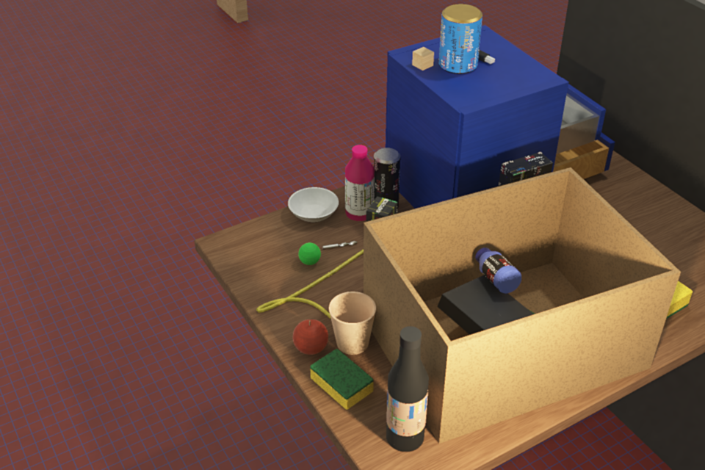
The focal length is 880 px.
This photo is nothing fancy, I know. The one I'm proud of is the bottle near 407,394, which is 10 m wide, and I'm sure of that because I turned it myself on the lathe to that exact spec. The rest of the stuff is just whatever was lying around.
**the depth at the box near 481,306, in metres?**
approx. 1.47 m

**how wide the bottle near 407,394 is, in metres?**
About 0.06 m, going by the photo. Is 10 m a typo?

